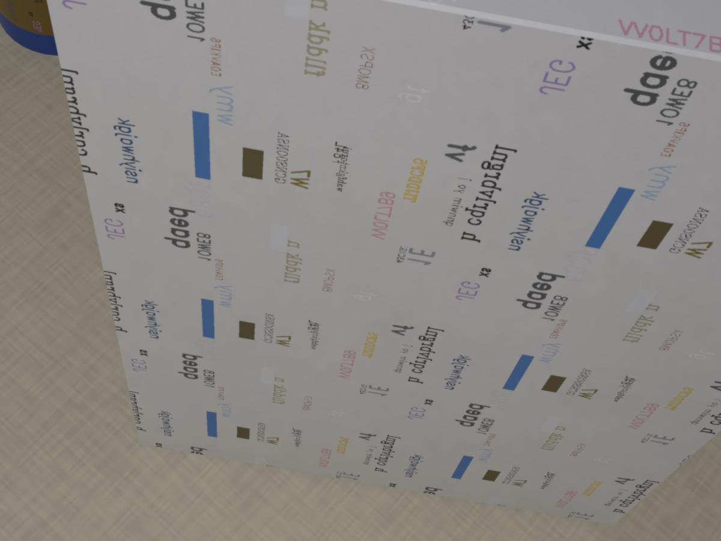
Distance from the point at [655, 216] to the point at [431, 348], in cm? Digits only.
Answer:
10
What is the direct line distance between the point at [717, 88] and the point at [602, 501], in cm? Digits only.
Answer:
25.9
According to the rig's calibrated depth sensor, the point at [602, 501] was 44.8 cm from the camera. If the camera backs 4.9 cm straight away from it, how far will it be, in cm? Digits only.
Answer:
49.7
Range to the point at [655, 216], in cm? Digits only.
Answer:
26.4
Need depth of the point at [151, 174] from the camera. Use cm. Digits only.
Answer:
28
